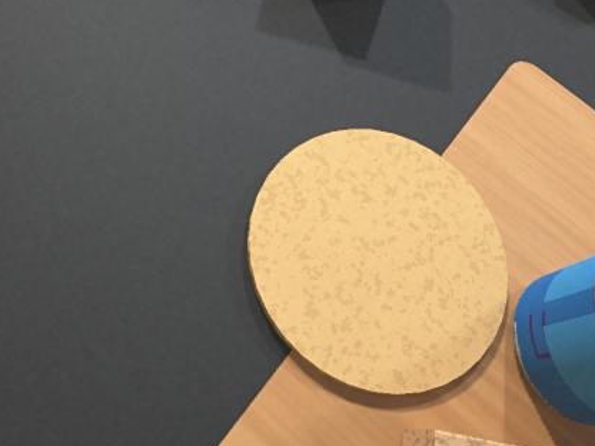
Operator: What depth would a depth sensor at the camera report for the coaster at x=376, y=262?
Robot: 191 mm
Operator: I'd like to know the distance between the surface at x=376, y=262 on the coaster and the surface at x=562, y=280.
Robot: 60 mm
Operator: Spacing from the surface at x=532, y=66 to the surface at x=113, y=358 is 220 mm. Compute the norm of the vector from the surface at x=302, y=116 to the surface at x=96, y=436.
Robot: 130 mm
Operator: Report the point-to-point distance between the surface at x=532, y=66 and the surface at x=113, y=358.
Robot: 220 mm
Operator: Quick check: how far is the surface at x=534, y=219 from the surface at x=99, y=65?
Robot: 181 mm
